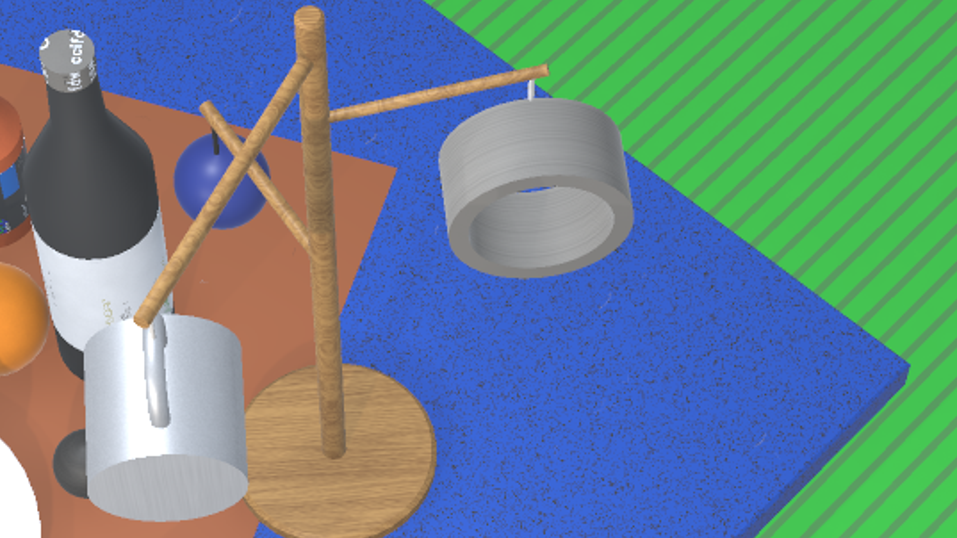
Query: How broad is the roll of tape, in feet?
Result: 0.3 ft
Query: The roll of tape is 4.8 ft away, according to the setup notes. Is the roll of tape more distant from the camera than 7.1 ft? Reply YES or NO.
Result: NO
